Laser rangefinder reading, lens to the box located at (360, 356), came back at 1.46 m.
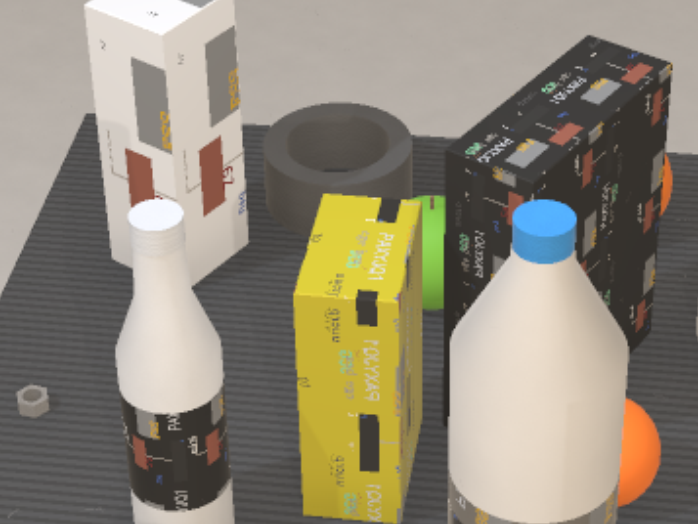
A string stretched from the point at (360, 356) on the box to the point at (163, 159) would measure 0.33 m.
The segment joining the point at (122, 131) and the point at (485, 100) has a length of 2.41 m.
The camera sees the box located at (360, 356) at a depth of 1.46 m.
